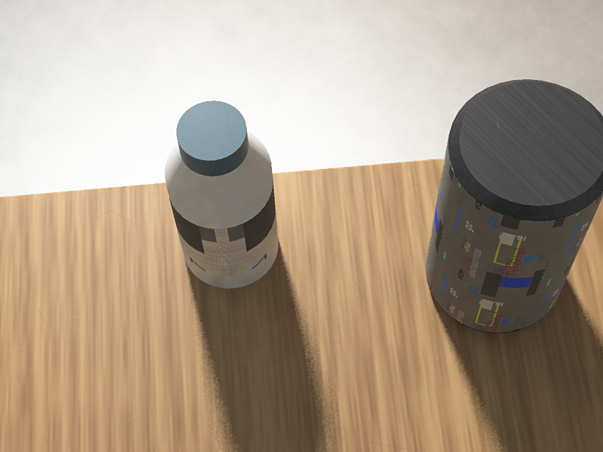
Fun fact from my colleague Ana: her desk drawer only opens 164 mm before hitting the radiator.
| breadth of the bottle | 47 mm. |
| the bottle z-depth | 486 mm. |
